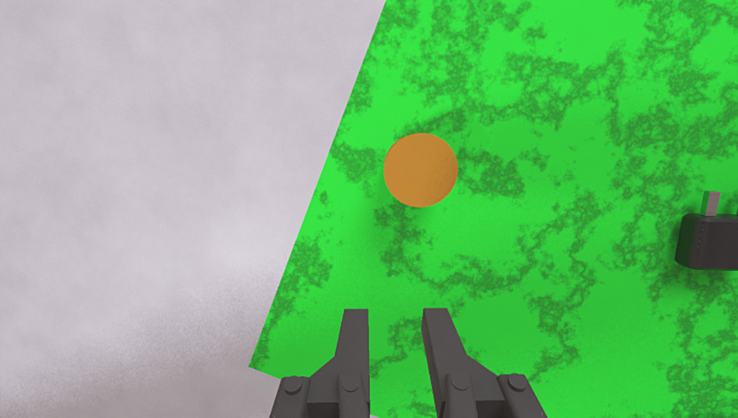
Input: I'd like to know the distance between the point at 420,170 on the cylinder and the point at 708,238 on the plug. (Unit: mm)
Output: 184 mm
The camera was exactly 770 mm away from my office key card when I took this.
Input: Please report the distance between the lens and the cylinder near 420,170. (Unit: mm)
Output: 191 mm
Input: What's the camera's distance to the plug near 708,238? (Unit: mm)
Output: 211 mm
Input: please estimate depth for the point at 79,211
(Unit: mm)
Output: 246 mm
